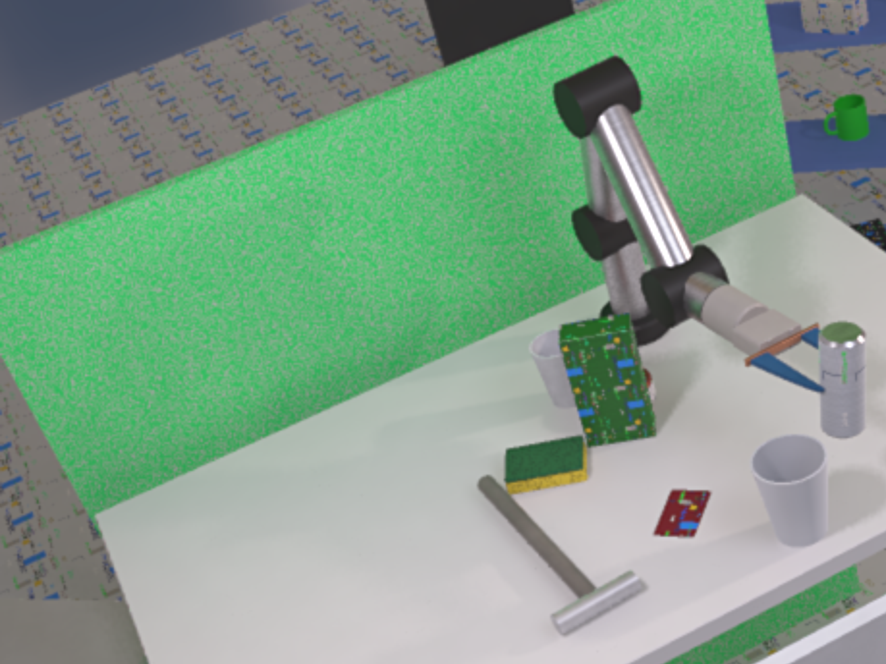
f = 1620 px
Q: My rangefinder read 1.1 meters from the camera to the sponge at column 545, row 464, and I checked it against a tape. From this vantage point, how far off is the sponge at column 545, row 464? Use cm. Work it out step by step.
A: Depth = 110.0 cm (your figure)
There's nothing to calculate: the depth is 110.0 cm.
